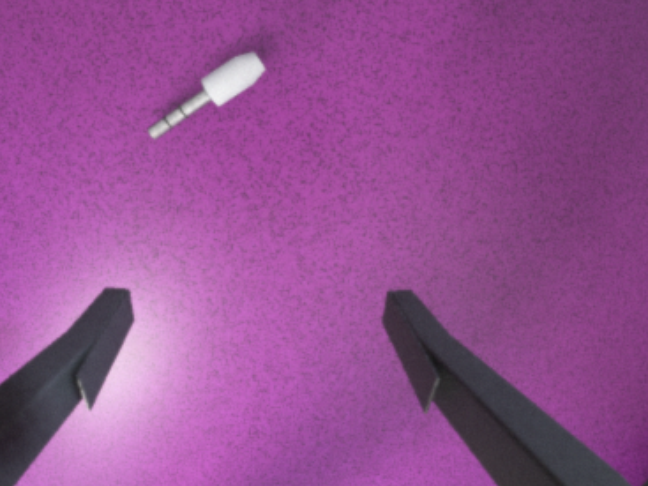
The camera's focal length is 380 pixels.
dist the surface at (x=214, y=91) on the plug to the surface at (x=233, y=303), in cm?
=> 9.9
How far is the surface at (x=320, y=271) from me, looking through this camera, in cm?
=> 18
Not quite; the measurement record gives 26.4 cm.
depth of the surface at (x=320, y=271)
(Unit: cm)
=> 26.4
